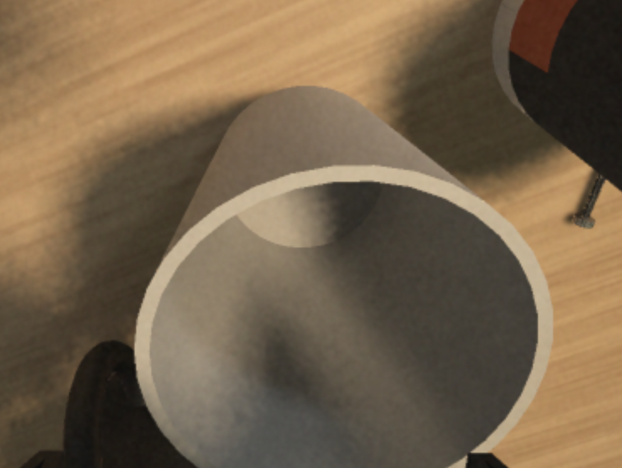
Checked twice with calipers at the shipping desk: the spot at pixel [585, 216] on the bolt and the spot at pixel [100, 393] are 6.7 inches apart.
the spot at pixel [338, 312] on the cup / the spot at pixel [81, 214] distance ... 3.7 inches.
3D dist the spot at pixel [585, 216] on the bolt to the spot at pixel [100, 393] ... 6.7 inches.
